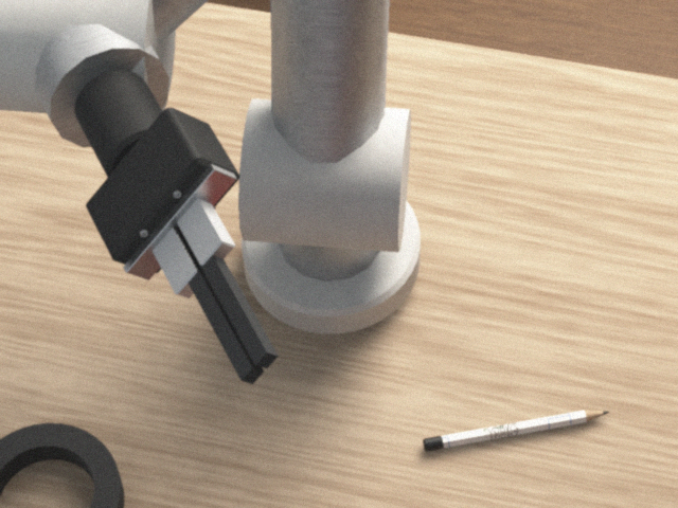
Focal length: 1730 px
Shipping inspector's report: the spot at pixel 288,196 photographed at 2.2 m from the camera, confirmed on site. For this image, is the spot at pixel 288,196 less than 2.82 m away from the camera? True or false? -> True
